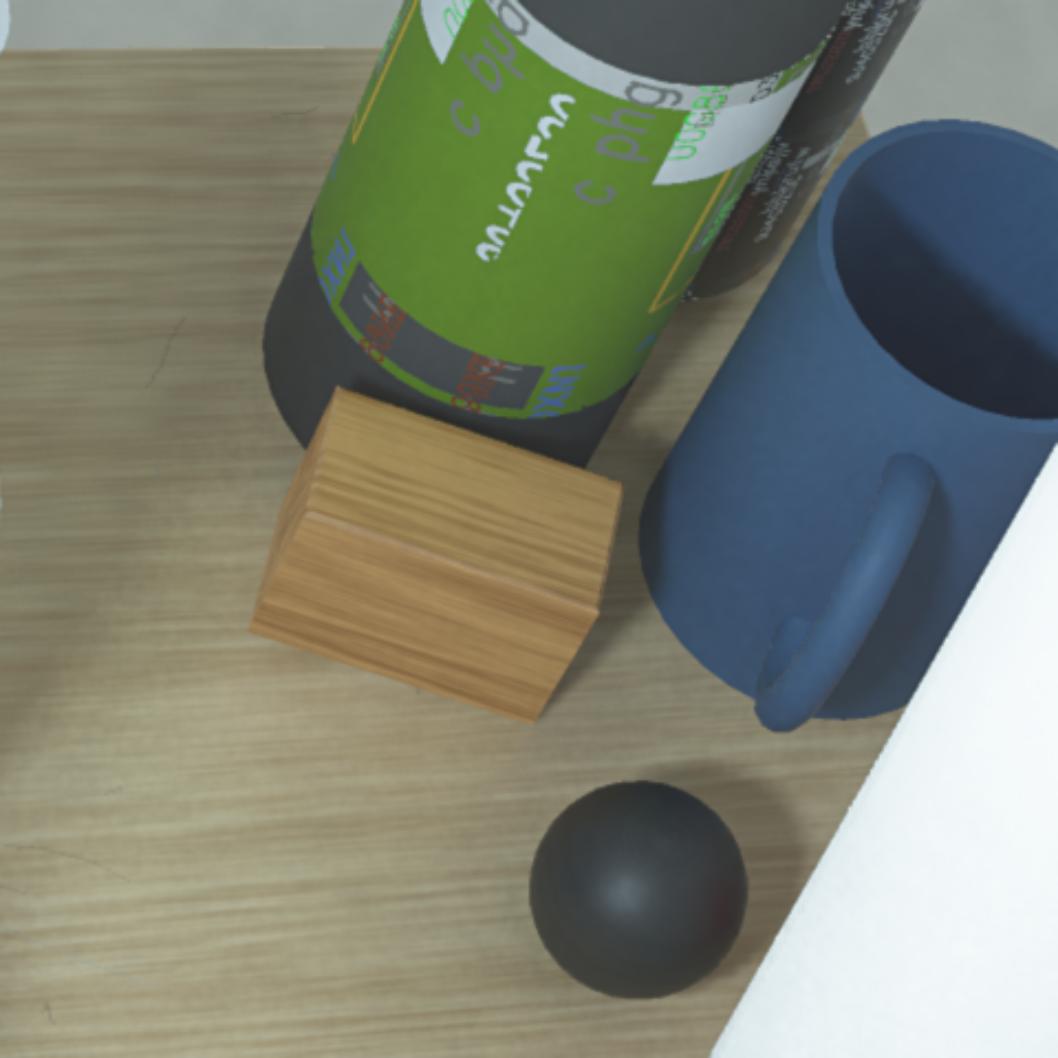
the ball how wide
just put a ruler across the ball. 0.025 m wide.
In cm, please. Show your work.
Physical size ≈ 2.5 cm, as given
So the width is 2.5 cm.
